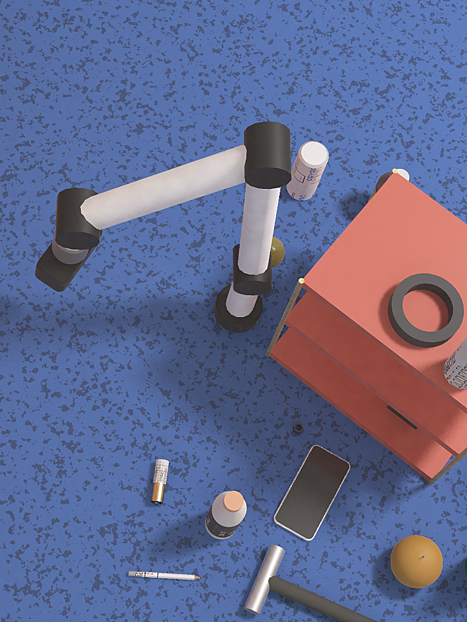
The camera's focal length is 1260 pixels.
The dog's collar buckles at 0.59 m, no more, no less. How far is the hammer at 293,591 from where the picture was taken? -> Around 2 m.
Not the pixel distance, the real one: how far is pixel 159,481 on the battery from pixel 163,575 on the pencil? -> Around 0.15 m.
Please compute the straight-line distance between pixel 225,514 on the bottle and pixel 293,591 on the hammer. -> Around 0.19 m.
